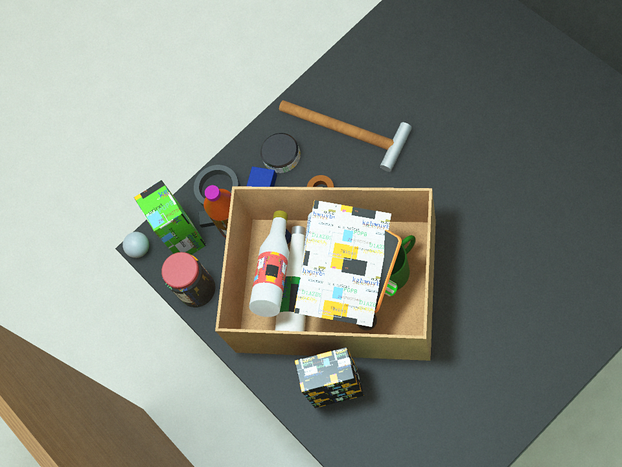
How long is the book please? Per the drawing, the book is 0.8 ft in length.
0.8 ft

